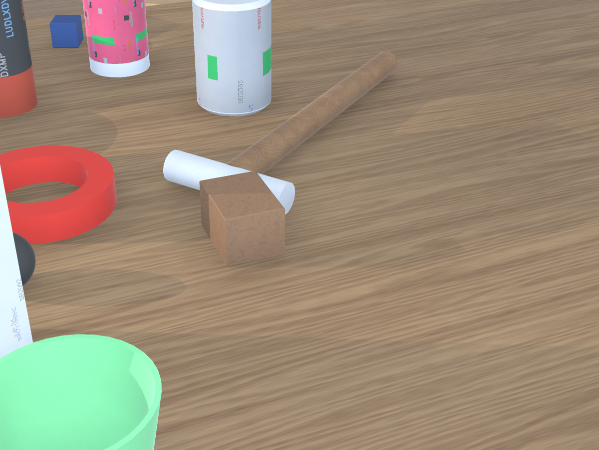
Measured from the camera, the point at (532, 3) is 1165 mm away.
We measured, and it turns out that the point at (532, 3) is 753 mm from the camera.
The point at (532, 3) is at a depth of 753 mm.
